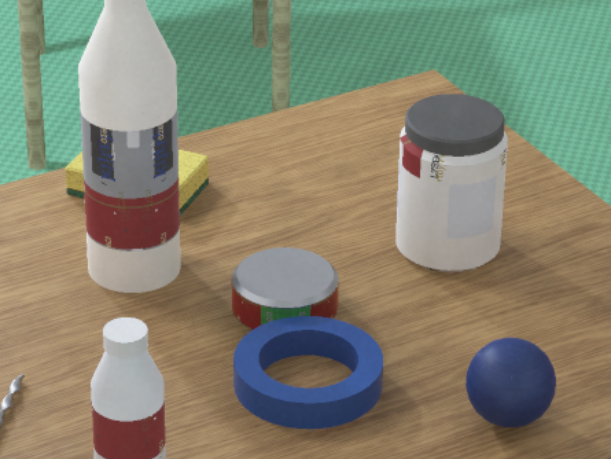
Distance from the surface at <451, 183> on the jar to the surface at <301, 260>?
It's about 13 centimetres.

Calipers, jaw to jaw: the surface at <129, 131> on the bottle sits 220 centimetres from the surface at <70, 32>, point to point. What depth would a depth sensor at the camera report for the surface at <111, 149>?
176 centimetres from the camera.

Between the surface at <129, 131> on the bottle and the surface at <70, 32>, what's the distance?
No need to estimate: it's 220 centimetres.

